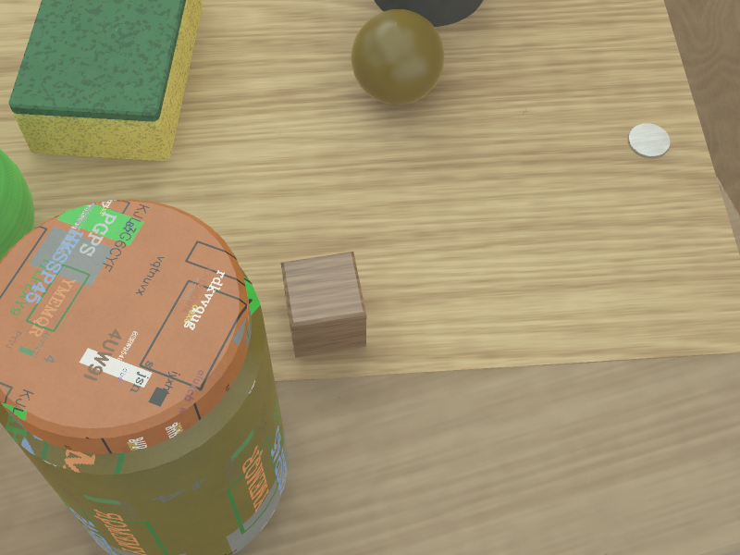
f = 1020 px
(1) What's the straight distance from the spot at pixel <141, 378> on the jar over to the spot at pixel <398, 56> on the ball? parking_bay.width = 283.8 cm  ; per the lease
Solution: It comes to 22.9 cm.
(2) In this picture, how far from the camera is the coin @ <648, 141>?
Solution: I'd say 46.8 cm.
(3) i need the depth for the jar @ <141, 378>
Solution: Somewhere near 26.7 cm.
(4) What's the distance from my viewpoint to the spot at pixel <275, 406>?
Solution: Depth: 33.1 cm.
